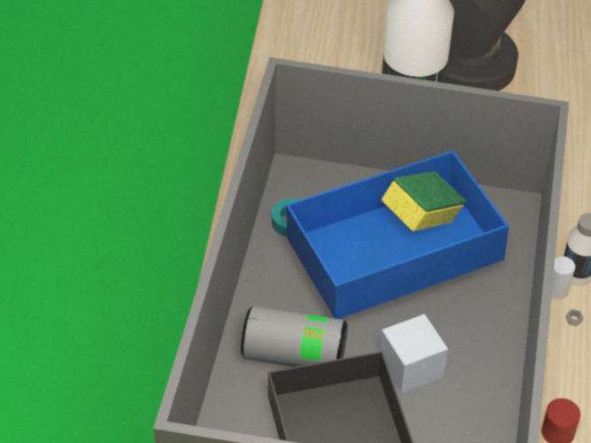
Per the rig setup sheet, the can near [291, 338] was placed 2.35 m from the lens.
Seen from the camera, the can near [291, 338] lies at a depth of 2.35 m.
